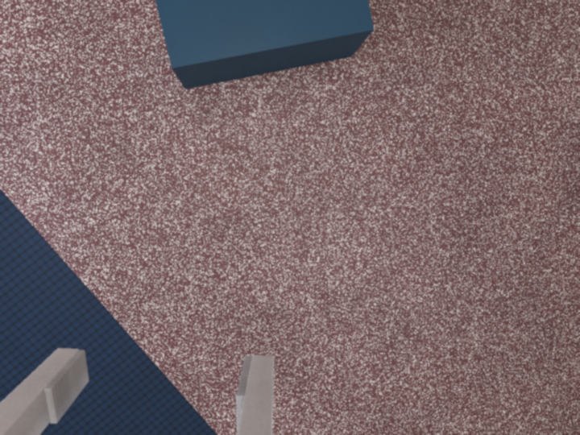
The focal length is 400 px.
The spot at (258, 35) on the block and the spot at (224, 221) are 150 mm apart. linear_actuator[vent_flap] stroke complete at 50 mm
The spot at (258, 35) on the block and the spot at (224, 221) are 150 mm apart.
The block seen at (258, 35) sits 278 mm from the camera.
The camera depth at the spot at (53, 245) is 332 mm.
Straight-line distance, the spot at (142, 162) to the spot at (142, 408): 1061 mm.
